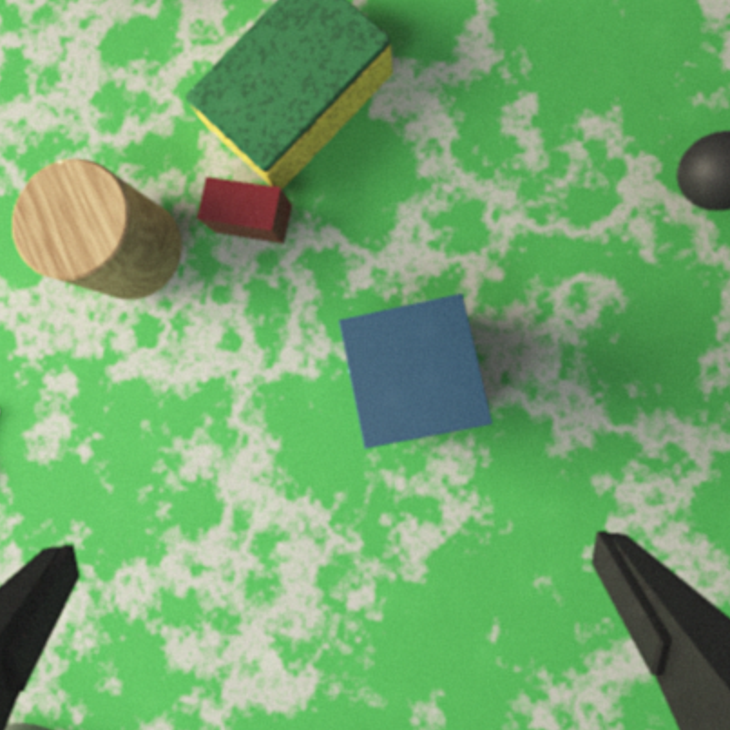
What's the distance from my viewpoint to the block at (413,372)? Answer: 27.9 centimetres.
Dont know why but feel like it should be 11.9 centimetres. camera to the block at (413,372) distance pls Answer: 27.9 centimetres.
